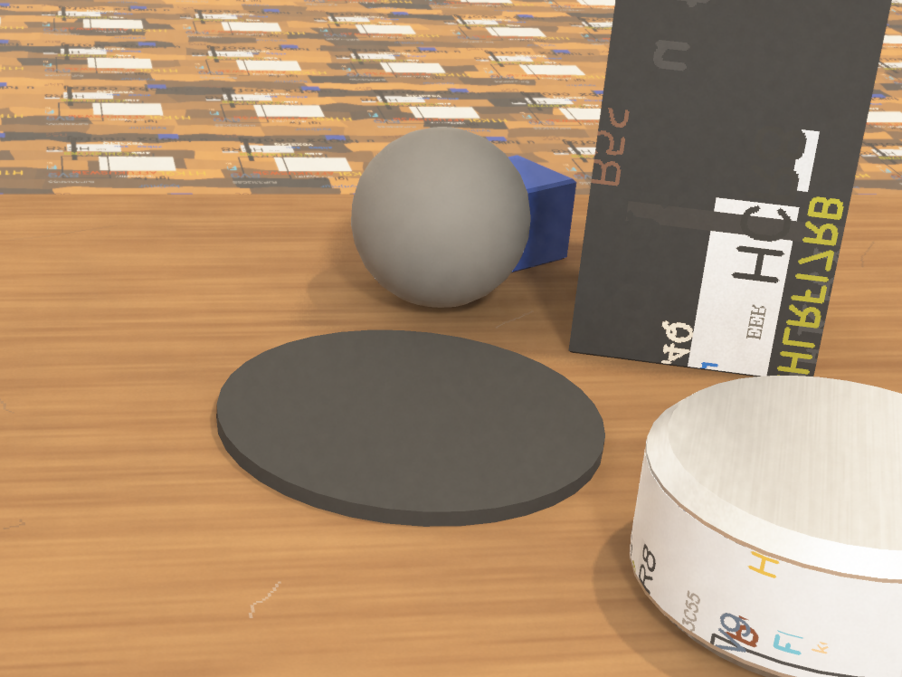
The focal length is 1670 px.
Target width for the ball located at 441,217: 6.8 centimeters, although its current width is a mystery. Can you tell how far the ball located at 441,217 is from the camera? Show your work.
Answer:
Real size ≈ 5.2 cm
Edges: (351, 217), (530, 217)
Apparent size = 530 - 351 = 179 px
Distance from the camera = focal length · real size / apparent size = 1670 · 5.2 / 179 = 48.5 cm
